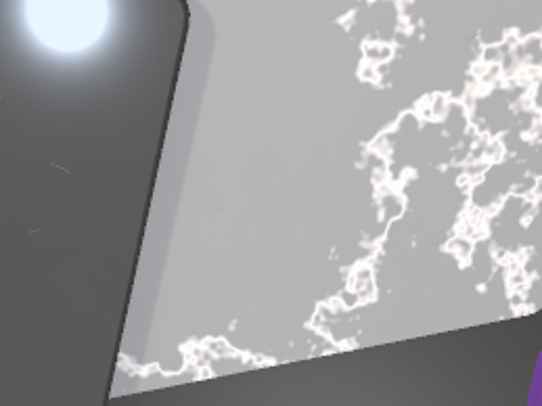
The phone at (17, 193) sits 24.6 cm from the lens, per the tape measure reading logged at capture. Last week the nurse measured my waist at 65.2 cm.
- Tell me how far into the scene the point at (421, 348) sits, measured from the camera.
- Approx. 30.7 cm
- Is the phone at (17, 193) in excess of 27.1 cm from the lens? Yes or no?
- No
